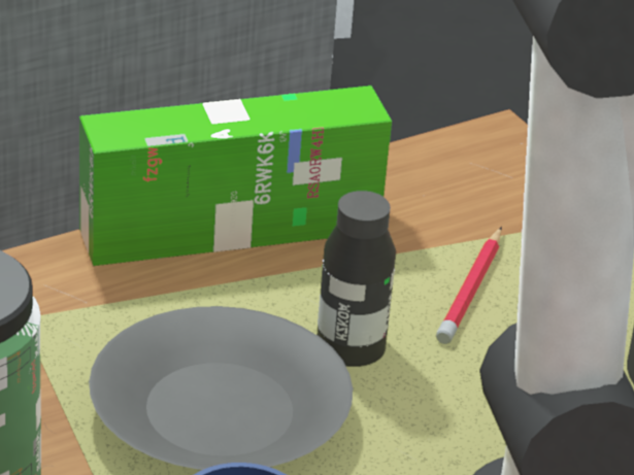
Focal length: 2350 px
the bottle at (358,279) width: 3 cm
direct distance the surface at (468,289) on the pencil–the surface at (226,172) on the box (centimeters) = 12
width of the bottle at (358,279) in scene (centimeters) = 3
